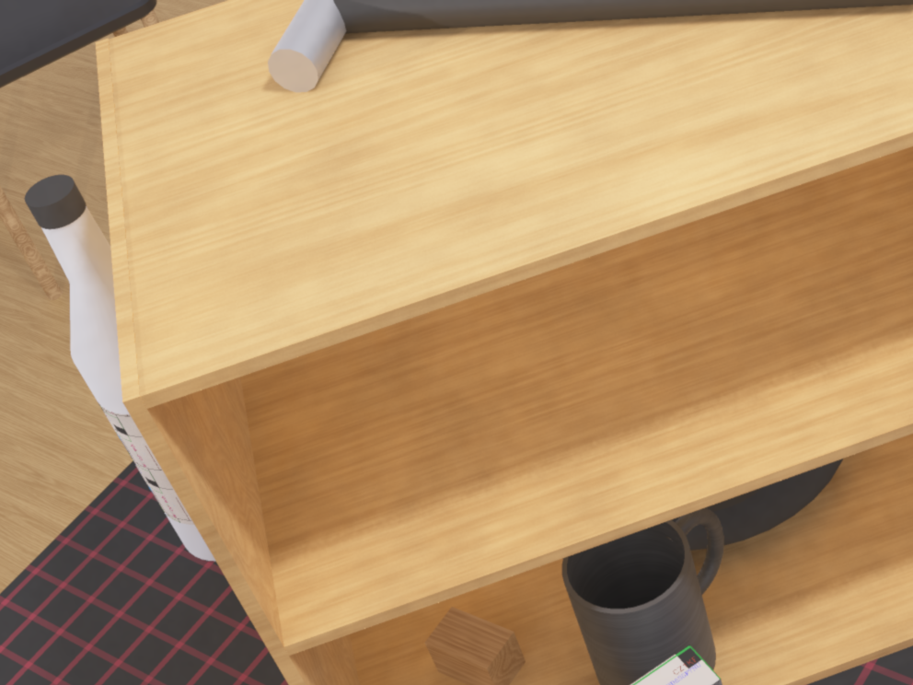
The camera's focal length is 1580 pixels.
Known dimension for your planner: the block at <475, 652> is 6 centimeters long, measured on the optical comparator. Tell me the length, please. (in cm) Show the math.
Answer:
Actual size = 6.0 cm (your figure)
No estimate is needed, so the answer is 6.0 cm.
